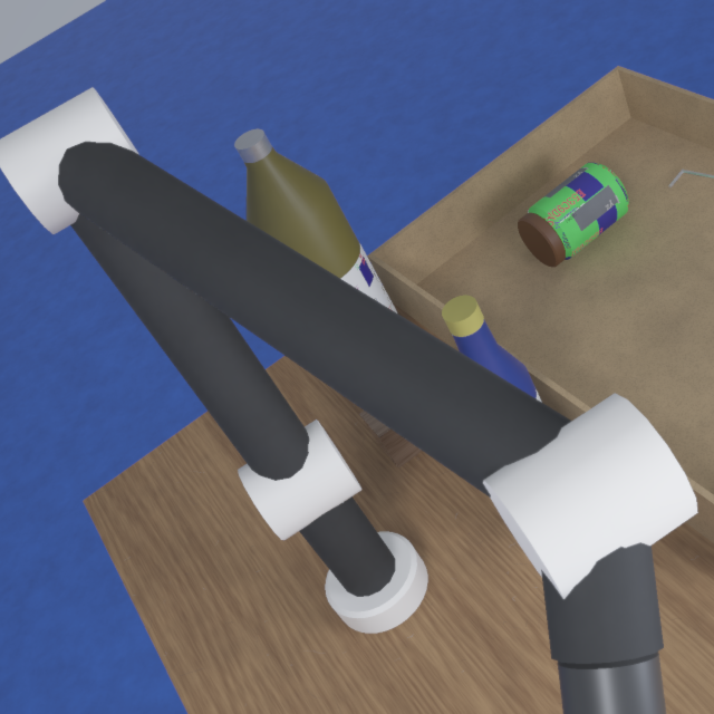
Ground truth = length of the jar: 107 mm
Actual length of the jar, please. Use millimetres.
107 mm

